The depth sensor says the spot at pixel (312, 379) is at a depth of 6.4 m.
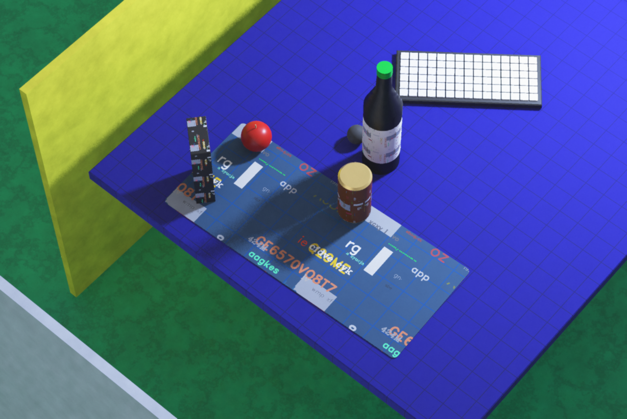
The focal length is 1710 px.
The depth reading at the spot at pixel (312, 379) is 6.4 m.
